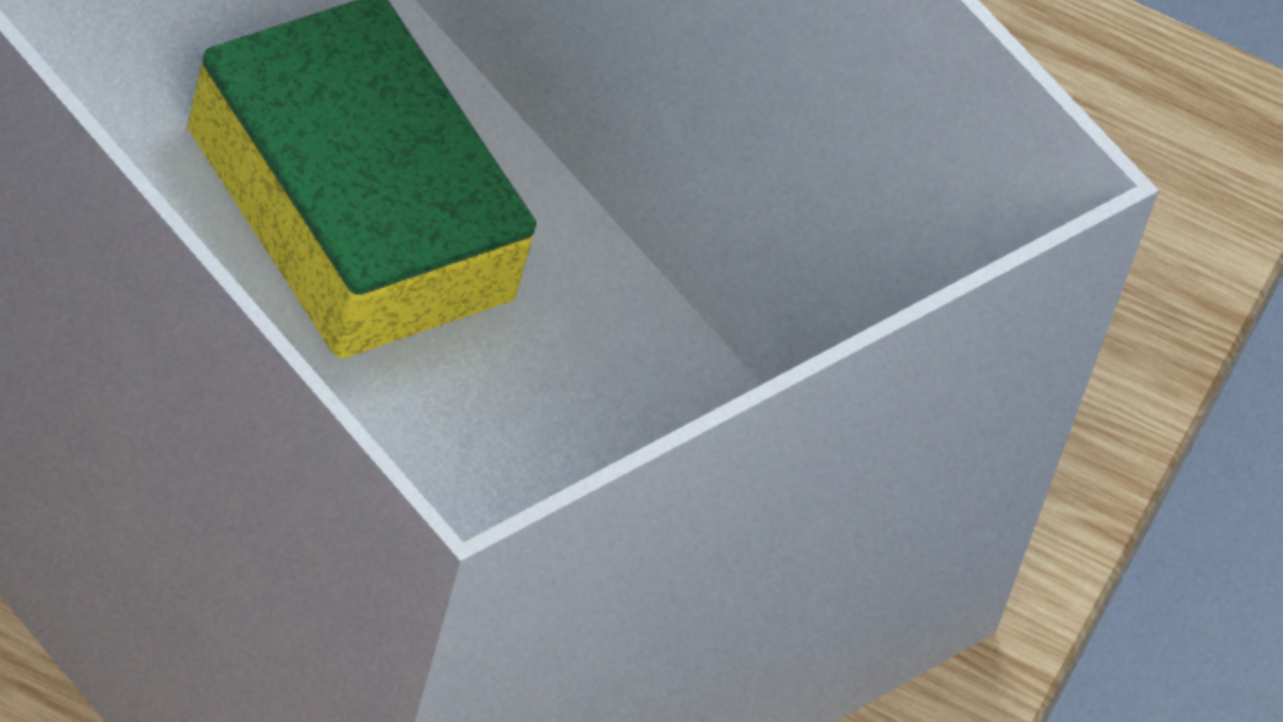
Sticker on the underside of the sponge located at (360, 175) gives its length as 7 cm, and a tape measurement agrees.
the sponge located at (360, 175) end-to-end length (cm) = 7
